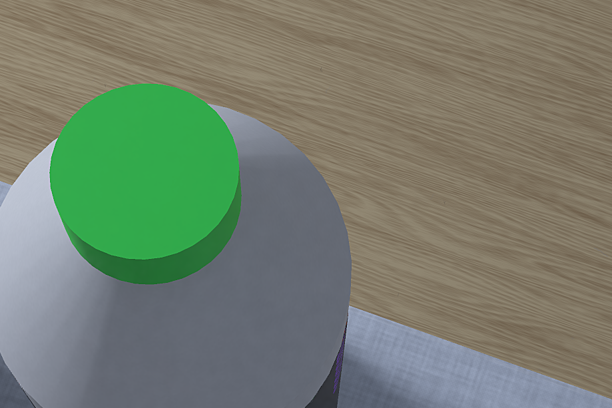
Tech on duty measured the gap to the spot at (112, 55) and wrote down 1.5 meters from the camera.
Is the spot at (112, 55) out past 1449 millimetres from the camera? Yes.
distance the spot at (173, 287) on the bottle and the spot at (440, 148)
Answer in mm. 1191 millimetres.
